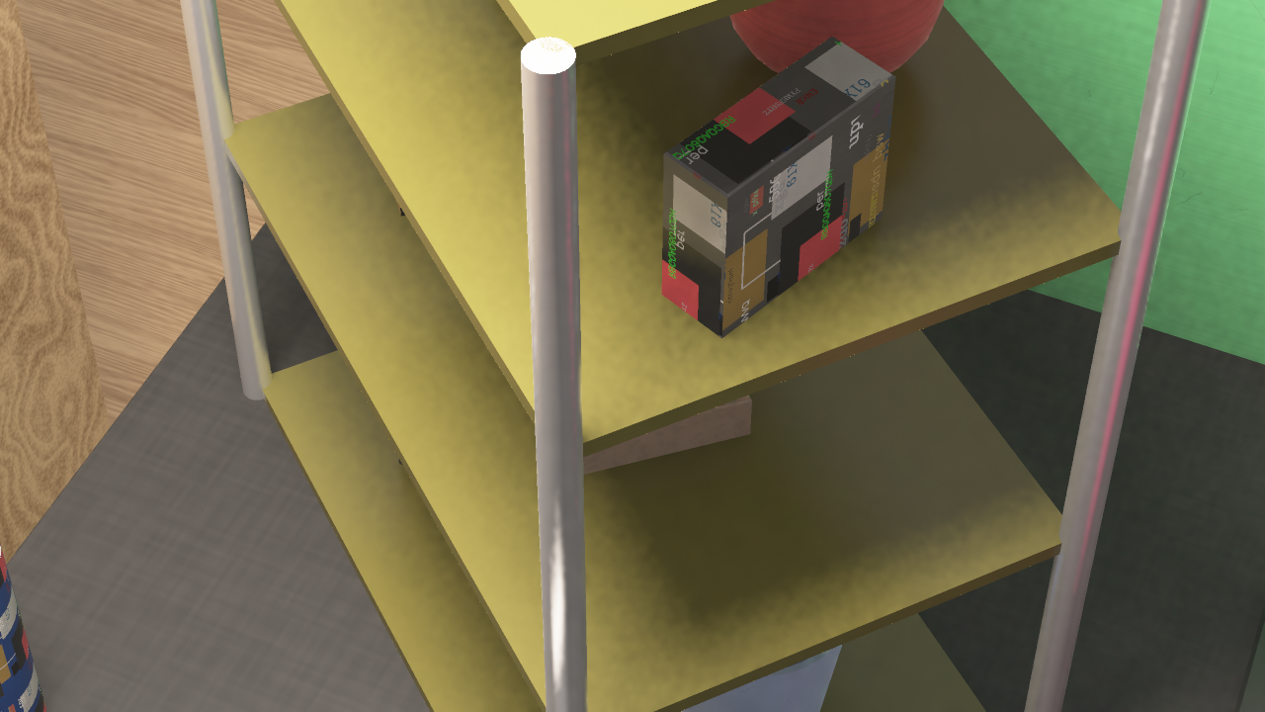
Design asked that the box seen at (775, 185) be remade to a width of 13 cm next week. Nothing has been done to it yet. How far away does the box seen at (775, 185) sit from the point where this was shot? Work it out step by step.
Physical span ≈ 10.0 cm
Edges: (662, 269), (893, 94)
Apparent span = √((893 - 662)² + (269 - 94)²) = 290 px
Focal length ≈ 2700 px
Depth = focal length × physical span / apparent span = 2700 × 10.0 / 290 = 93.1 cm
